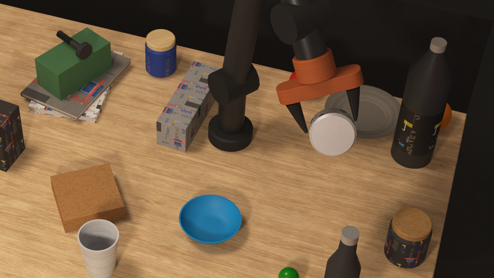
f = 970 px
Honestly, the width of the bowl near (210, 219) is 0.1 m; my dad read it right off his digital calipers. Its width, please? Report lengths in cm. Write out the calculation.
Real size: about 10.0 cm (given)
So the width is 10.0 cm.
